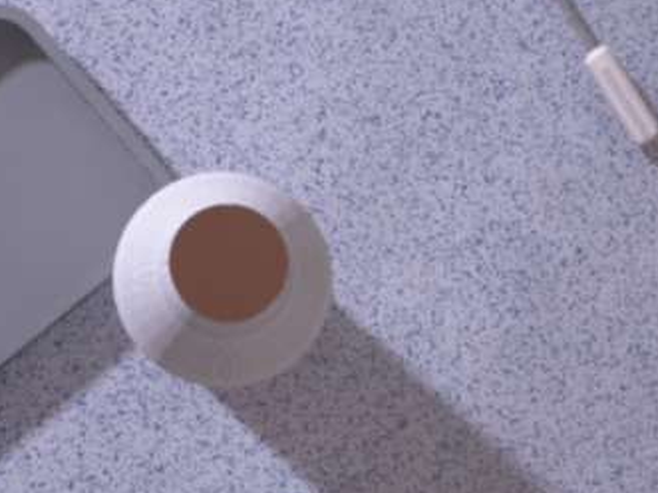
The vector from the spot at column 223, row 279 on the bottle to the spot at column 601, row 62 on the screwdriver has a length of 10.8 inches.
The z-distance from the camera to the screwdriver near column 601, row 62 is 16.3 inches.
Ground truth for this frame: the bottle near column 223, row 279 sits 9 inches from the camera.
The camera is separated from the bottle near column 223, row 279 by 9 inches.
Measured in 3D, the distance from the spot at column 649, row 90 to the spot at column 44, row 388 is 13.9 inches.
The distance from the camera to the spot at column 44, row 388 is 15.8 inches.
